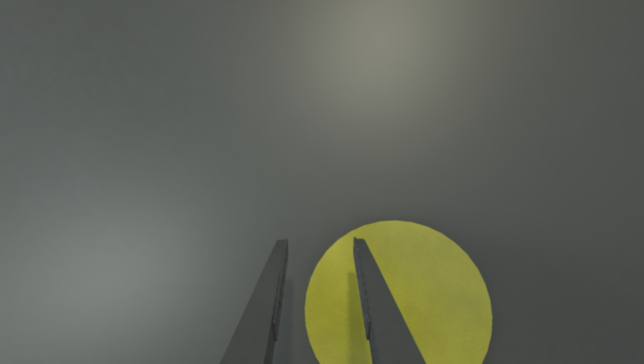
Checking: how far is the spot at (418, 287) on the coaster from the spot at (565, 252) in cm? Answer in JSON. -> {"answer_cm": 7.4}
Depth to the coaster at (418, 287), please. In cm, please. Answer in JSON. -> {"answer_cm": 16.3}
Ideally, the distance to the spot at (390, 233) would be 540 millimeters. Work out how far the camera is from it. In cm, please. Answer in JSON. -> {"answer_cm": 16.7}
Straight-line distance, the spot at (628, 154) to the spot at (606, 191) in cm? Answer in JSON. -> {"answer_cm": 2.2}
